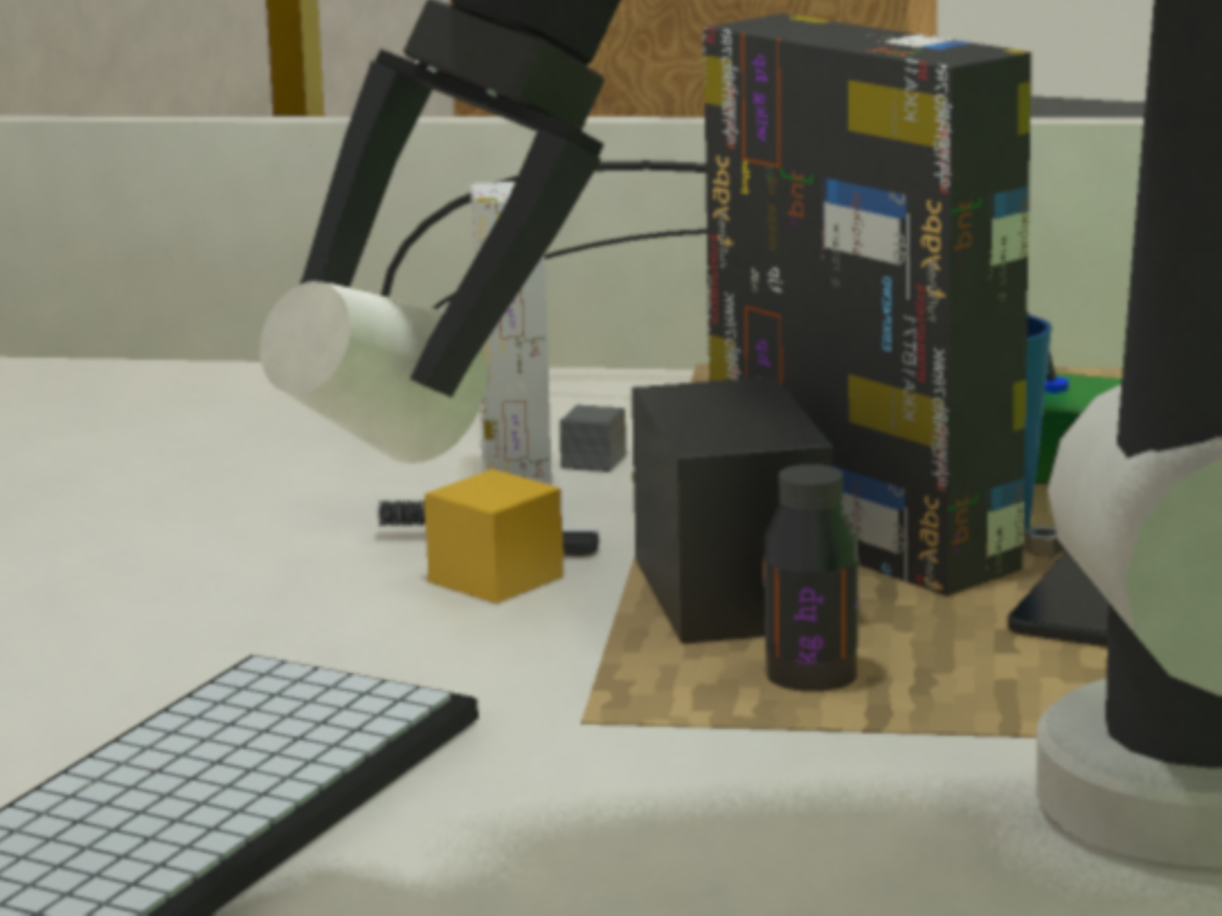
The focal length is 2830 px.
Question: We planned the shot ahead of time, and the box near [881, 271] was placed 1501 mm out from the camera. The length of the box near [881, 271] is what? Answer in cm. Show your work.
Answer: Depth = 150.1 cm (your figure)
Opposite edges: (858, 564), (867, 28)
Apparent size = √((867 − 858)² + (564 − 28)²) = 536 px
Actual size = depth × apparent size / focal length = 150.1 × 536 / 2830 = 28.4 cm
